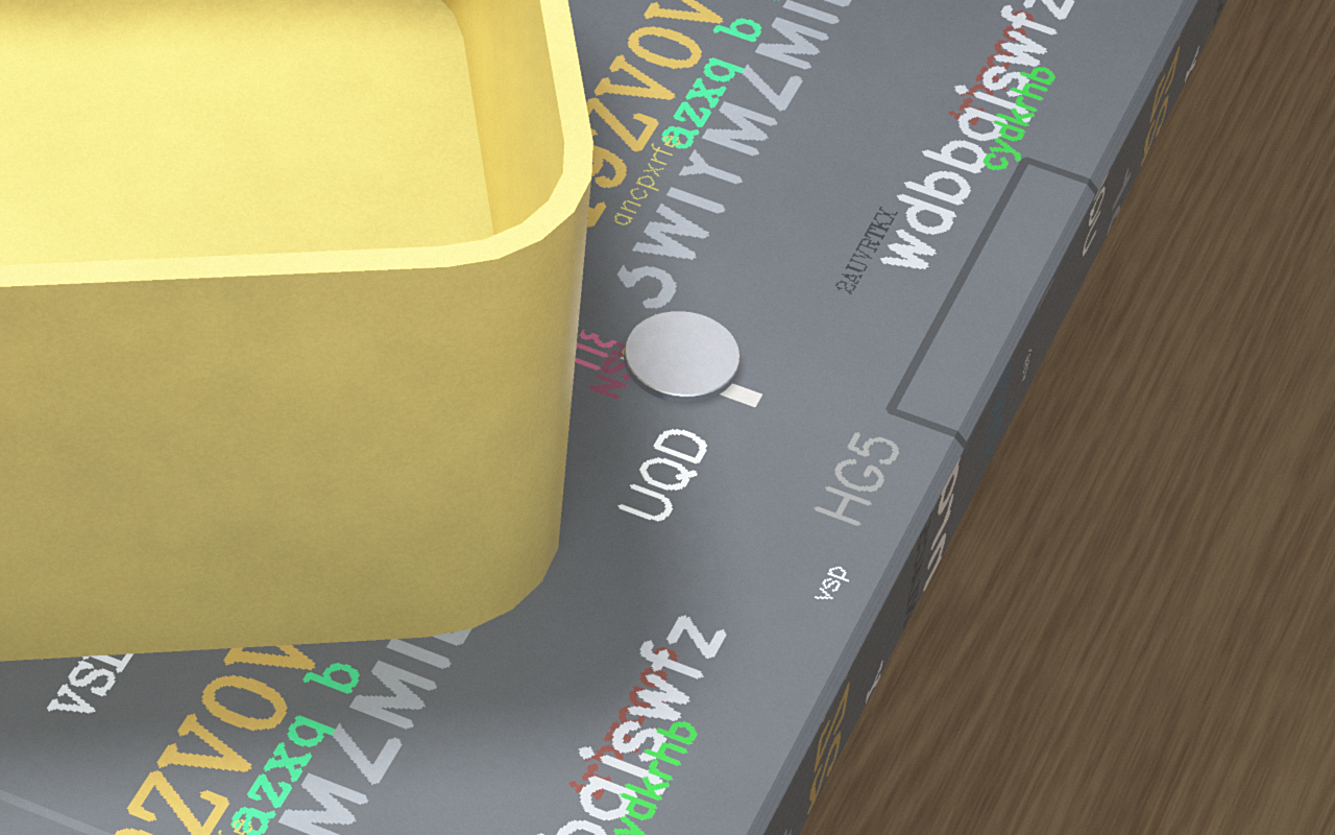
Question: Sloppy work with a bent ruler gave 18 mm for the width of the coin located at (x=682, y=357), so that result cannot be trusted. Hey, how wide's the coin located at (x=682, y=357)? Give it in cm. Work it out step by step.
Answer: Depth ≈ 75.5 cm
Endpoints: (625, 350), (738, 363)
Apparent size = √((738 - 625)² + (363 - 350)²) = 114 px
Focal length ≈ 4480 px
True size = depth × apparent size / focal length = 75.5 × 114 / 4480 = 1.9 cm
